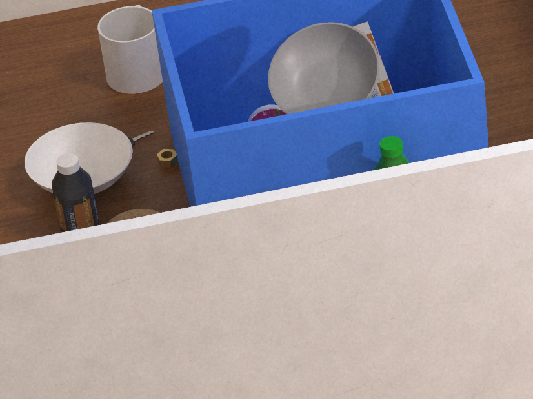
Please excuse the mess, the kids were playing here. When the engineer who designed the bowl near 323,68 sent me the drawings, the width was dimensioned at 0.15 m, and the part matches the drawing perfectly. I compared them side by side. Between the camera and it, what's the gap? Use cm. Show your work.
True size ≈ 15.0 cm (from the question)
Opposite edges: (268, 75), (377, 54)
Size in the image = √((377 - 268)² + (75 - 54)²) = 111 px
Focal length ≈ 2820 px
Depth = focal length × true size / size in the image = 2820 × 15.0 / 111 = 381.1 cm
